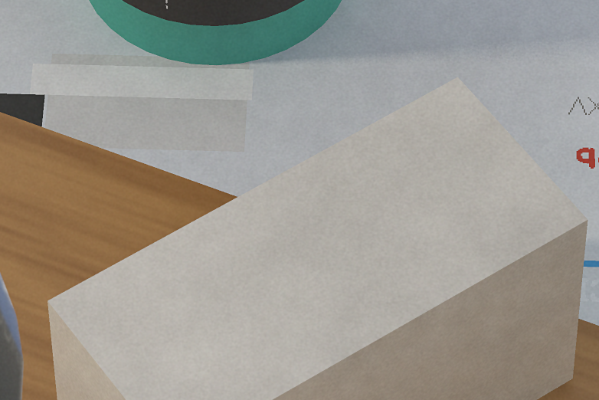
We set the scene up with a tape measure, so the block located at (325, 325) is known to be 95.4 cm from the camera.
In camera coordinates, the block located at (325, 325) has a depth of 95.4 cm.
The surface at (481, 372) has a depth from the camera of 99.7 cm.
